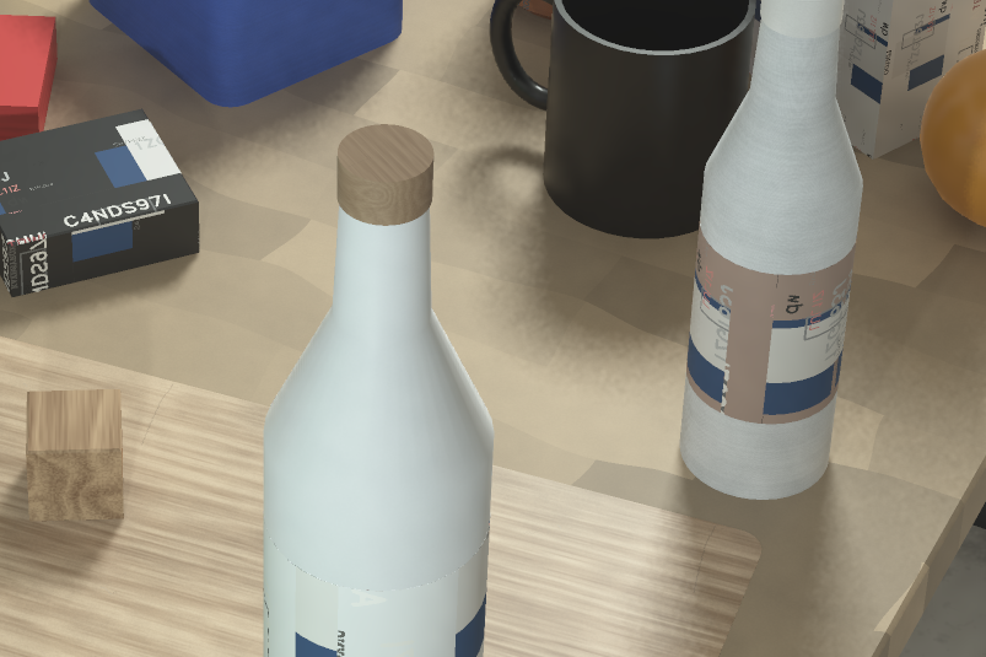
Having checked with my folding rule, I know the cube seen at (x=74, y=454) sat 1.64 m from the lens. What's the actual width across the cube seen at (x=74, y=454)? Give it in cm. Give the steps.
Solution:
Distance from the camera = 164.0 cm (from the question)
Endpoints: (26, 456), (121, 453)
Span in pixels = √((121 − 26)² + (456 − 453)²) = 95 px
Focal length ≈ 3600 px
Physical span = distance from the camera × span in pixels ÷ focal length = 164.0 × 95 ÷ 3600 = 4.3 cm
